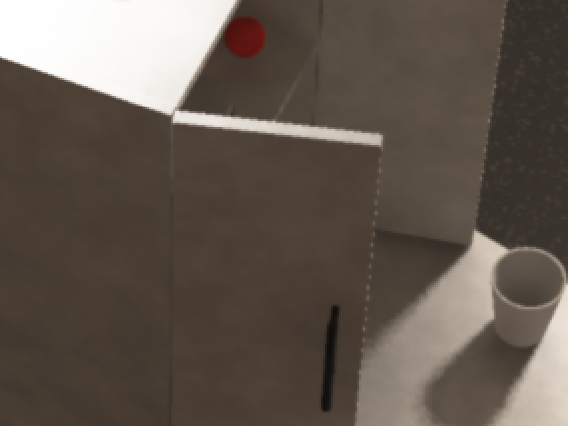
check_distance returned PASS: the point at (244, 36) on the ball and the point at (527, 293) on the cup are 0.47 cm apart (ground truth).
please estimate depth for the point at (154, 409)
3.1 m.
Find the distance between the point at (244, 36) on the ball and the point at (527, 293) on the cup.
About 0.47 m, going by the photo. Is 0.47 cm a typo?
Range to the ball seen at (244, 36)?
3.11 m.
